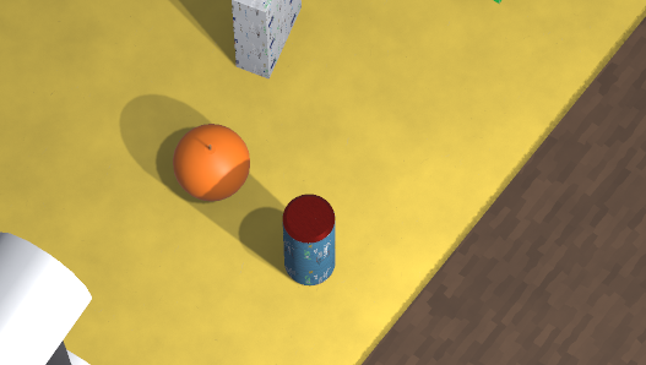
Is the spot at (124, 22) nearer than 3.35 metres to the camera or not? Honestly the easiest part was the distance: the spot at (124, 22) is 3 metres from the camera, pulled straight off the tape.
yes

